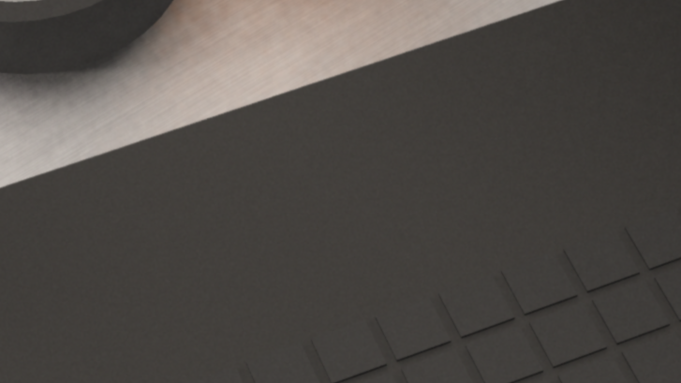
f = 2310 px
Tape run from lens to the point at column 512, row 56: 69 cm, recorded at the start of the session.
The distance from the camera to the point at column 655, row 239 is 64 cm.
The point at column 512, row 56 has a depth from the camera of 69 cm.
